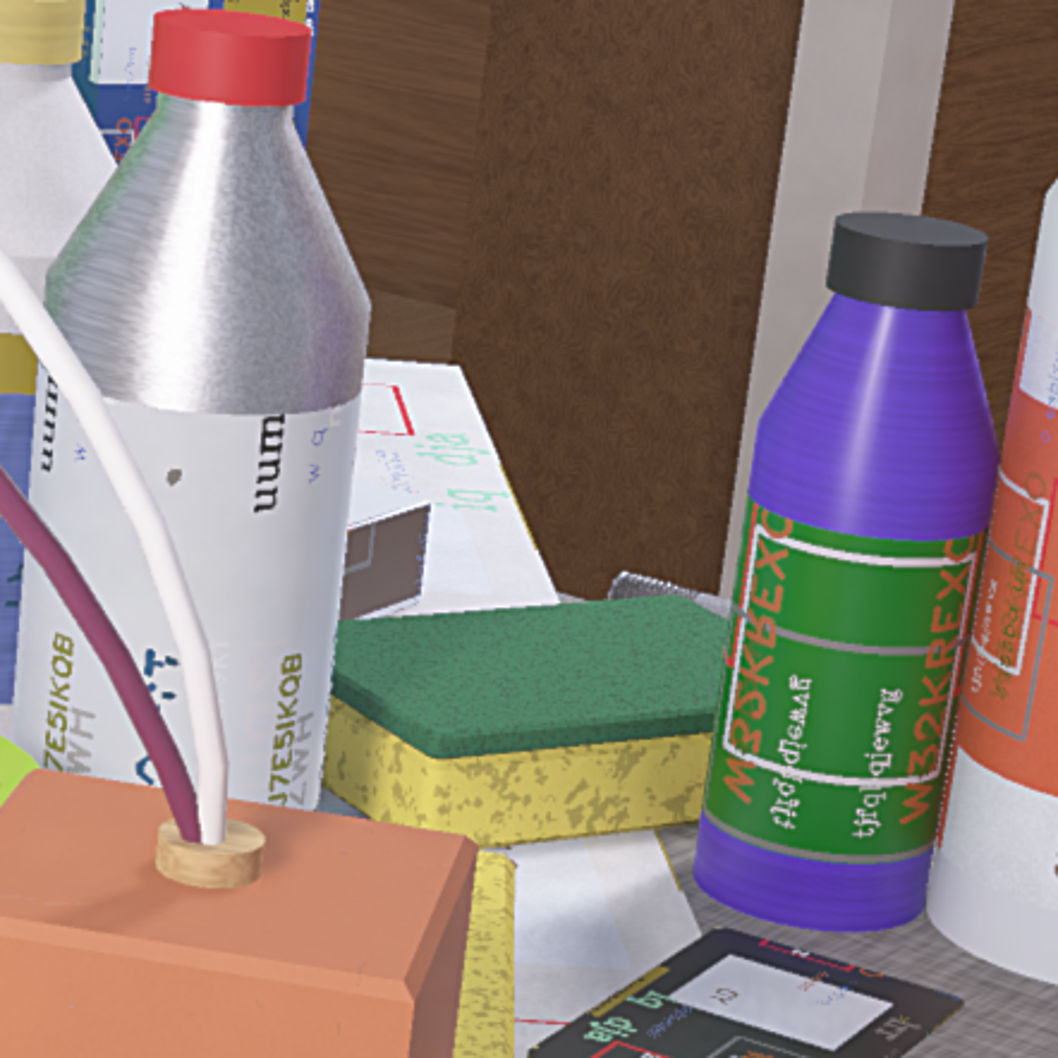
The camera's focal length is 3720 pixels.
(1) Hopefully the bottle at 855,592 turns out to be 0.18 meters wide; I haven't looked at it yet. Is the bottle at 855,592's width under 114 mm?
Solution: Yes
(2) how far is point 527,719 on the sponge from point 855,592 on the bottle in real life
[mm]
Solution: ~80 mm
